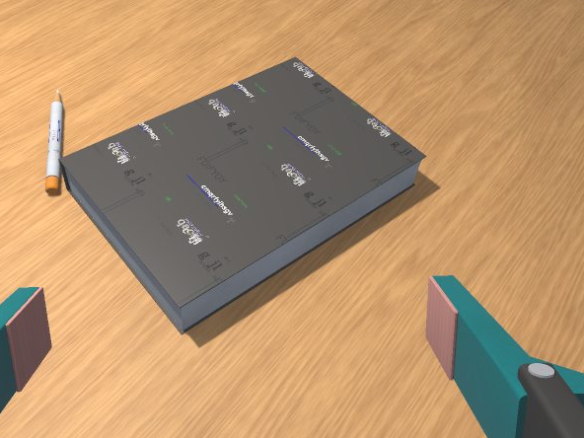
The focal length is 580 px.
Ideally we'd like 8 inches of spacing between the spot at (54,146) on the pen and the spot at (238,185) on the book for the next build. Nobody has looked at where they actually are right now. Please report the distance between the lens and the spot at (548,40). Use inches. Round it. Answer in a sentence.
The camera sees the spot at (548,40) at a depth of 24 inches.

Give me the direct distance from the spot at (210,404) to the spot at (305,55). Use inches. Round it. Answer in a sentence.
Measured in 3D, the distance from the spot at (210,404) to the spot at (305,55) is 14 inches.

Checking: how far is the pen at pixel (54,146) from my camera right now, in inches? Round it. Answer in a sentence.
Along the camera's viewing axis, the pen at pixel (54,146) is 17 inches out.

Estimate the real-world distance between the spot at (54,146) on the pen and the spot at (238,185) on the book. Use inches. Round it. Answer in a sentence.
The distance from the spot at (54,146) on the pen to the spot at (238,185) on the book is 6 inches.

